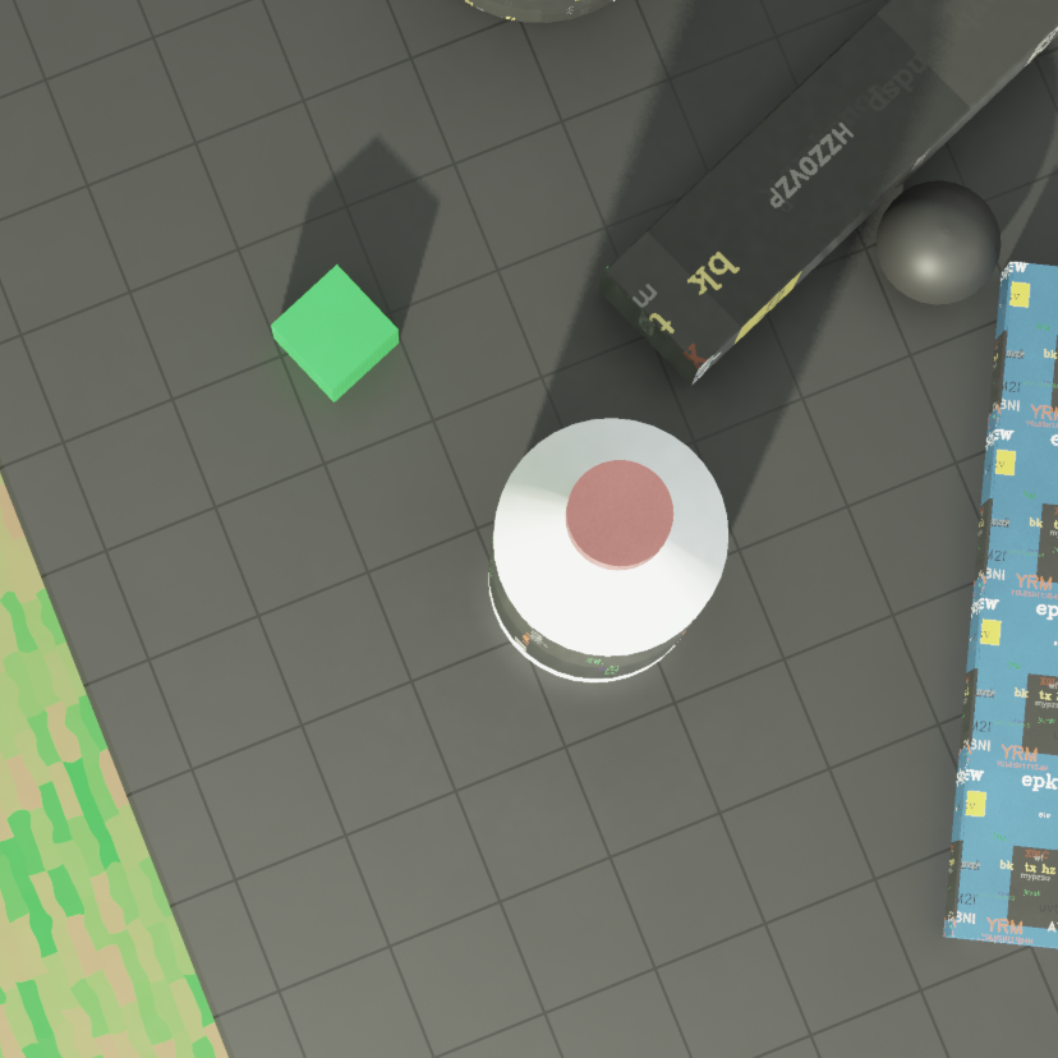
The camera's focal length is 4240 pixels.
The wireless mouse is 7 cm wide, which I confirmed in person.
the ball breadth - 4 cm
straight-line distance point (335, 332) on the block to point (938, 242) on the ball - 19 cm
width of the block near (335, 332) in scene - 3 cm
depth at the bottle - 118 cm
